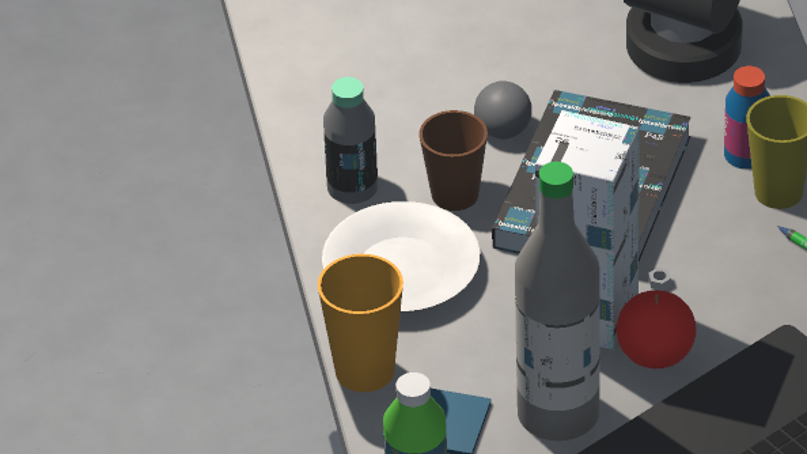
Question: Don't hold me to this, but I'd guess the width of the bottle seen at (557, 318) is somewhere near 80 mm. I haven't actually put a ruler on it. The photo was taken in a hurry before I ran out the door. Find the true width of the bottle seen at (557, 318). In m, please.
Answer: 0.07 m wide.

